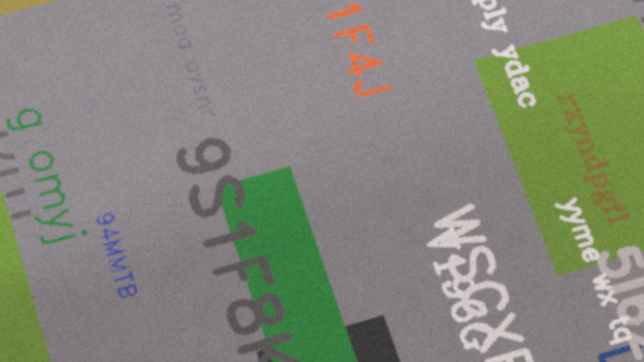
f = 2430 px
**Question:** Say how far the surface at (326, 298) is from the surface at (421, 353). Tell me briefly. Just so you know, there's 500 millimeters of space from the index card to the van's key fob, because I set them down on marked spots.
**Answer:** Measured in 3D, the distance from the surface at (326, 298) to the surface at (421, 353) is 20 millimeters.

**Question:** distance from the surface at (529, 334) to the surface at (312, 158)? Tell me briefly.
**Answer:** As the crow flies, the surface at (529, 334) to the surface at (312, 158) is 53 millimeters.

